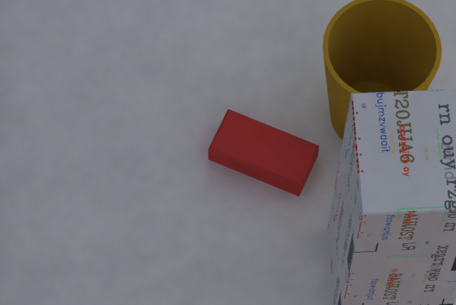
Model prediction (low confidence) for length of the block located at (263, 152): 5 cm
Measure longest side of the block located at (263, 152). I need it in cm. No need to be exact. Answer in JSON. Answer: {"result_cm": 6}
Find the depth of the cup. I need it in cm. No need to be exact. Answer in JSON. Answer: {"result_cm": 122}
